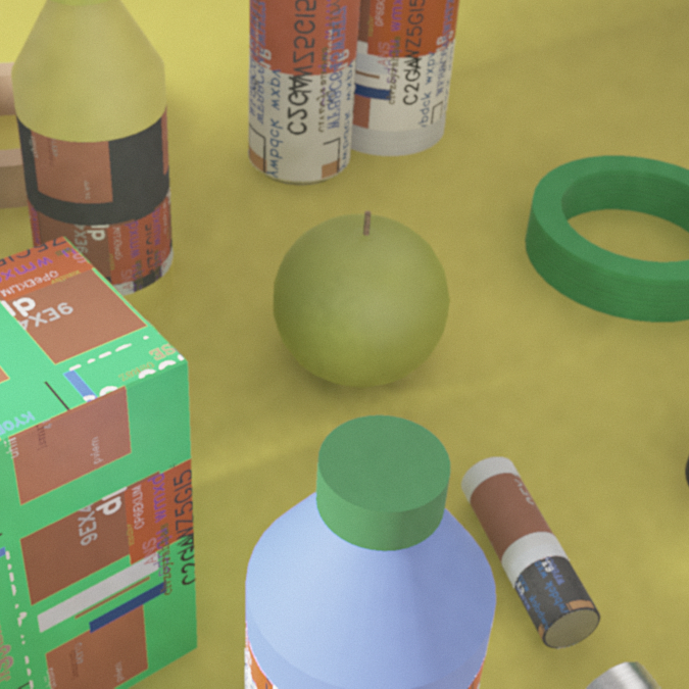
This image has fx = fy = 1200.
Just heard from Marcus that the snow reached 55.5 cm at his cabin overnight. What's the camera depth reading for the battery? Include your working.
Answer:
Actual size: about 7.2 cm
Endpoints: (482, 460), (578, 641)
Size in pixels = sqrt((578 - 482)^2 + (641 - 460)^2) = 205 px
Distance from the camera = focal length * actual size / size in pixels = 1200 * 7.2 / 205 = 42.1 cm
